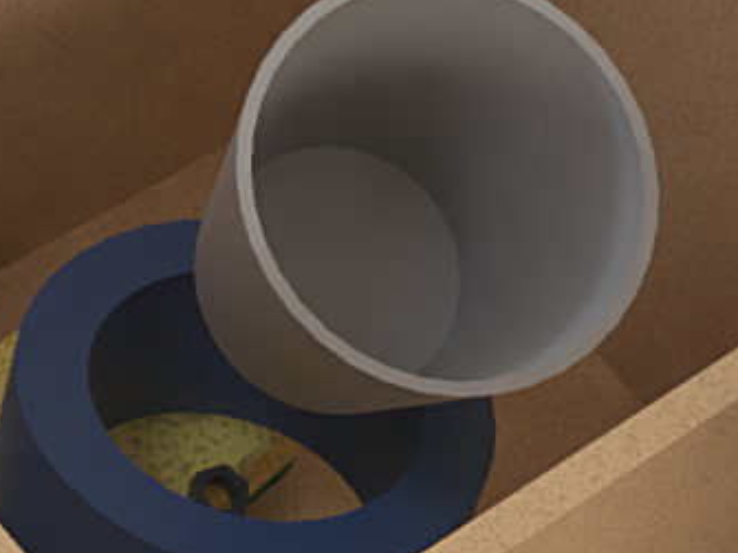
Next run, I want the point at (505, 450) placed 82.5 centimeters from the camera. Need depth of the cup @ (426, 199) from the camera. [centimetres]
It's about 93.8 centimeters away.

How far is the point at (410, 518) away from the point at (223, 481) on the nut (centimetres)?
About 7.8 centimeters apart.

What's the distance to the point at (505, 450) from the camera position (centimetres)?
103.9 centimeters or so.

